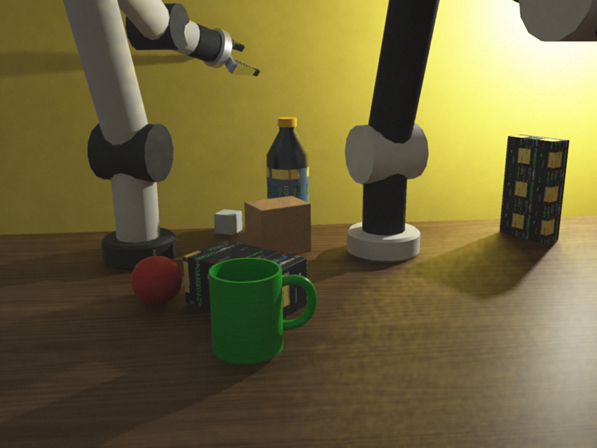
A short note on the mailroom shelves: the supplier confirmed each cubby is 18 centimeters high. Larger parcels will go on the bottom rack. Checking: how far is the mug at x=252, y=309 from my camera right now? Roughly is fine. 57 centimeters.
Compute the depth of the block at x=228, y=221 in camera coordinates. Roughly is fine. 100 centimeters.
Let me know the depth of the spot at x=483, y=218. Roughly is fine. 146 centimeters.
